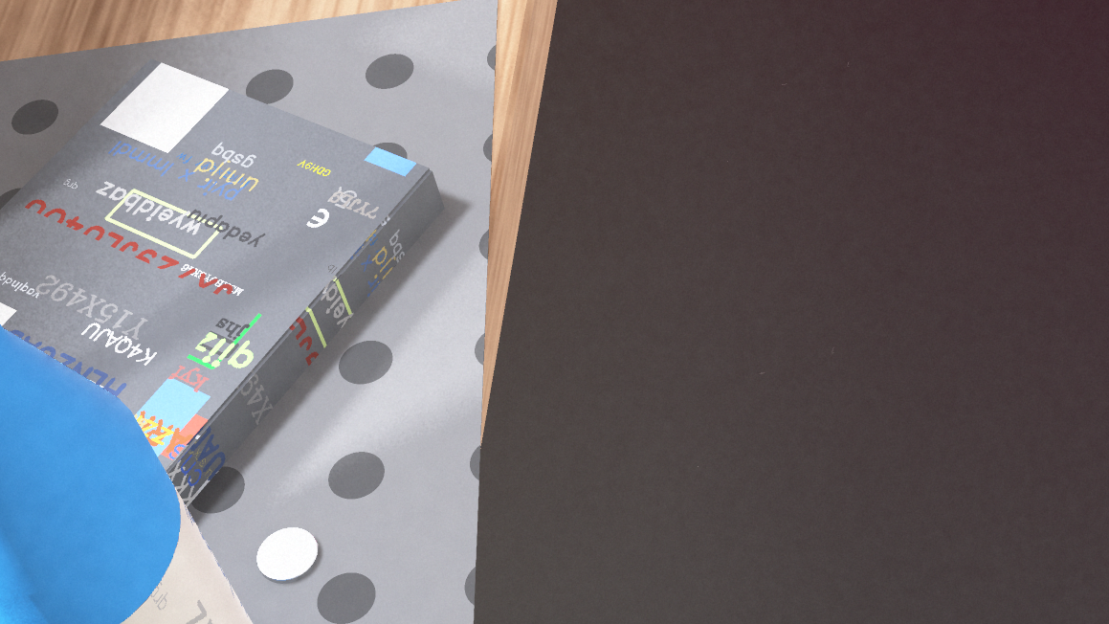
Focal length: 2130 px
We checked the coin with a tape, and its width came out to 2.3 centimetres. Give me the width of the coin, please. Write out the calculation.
Physical size = 2.3 cm, as given
No estimate is needed, so the answer is 2.3 cm.
